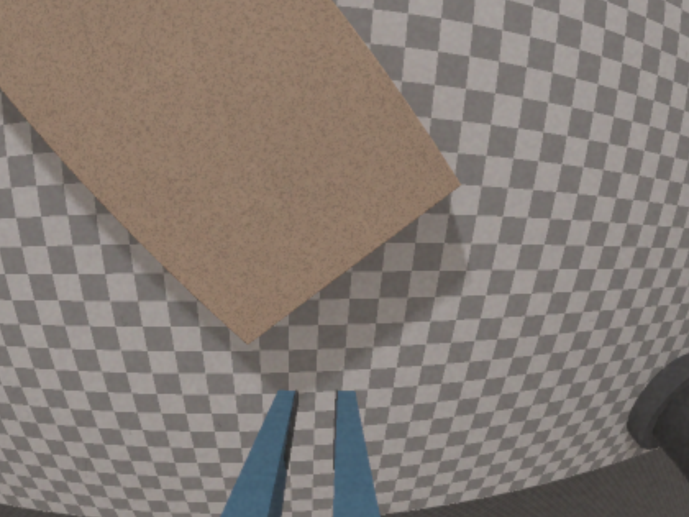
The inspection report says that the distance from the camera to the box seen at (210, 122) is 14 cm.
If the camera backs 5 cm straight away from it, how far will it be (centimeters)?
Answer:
19
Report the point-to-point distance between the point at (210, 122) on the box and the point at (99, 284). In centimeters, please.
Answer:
9.6
